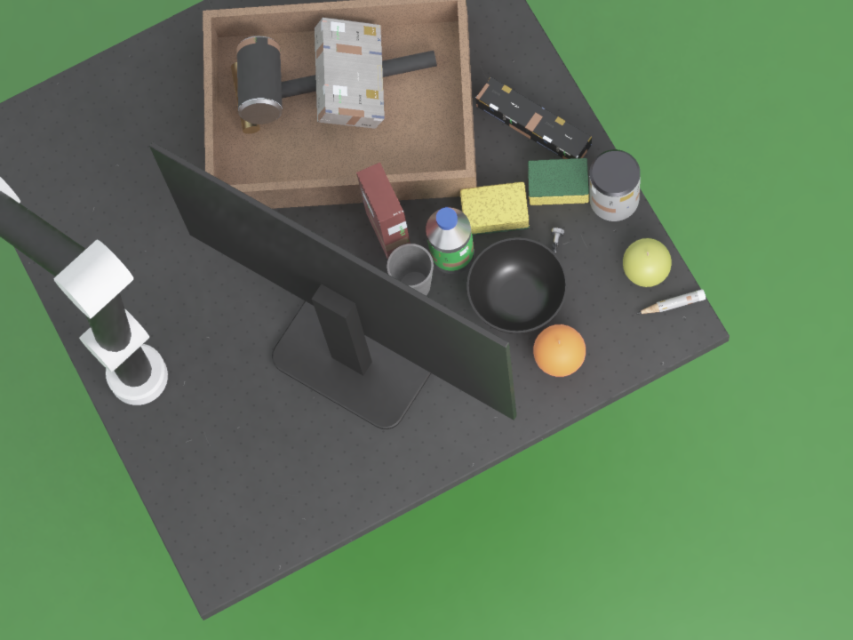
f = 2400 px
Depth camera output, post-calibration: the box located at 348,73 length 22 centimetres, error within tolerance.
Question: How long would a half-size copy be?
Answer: Going by the figure you gave, it's 11 centimetres.

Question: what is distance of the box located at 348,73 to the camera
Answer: Depth: 485 centimetres.

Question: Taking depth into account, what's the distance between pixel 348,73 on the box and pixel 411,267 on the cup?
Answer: Straight line: 42 centimetres.

